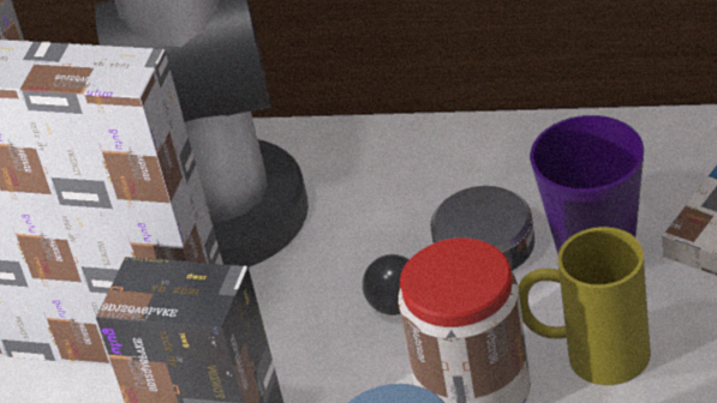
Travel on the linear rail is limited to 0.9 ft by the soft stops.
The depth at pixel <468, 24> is 6.9 ft.
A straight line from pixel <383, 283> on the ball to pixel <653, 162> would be 0.9 ft long.
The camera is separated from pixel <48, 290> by 5.4 ft.
